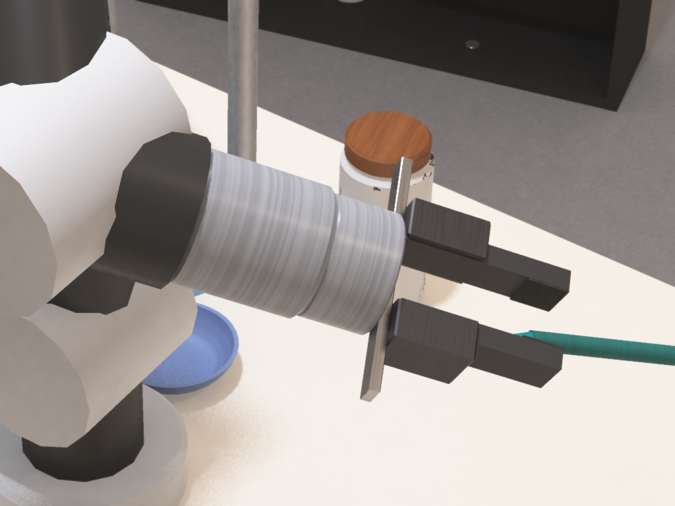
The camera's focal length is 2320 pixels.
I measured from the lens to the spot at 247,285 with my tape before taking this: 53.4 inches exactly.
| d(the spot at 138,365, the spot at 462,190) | 91.6 inches |
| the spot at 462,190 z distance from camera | 156 inches |
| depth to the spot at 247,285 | 53.4 inches |
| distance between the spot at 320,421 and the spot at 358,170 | 8.1 inches |
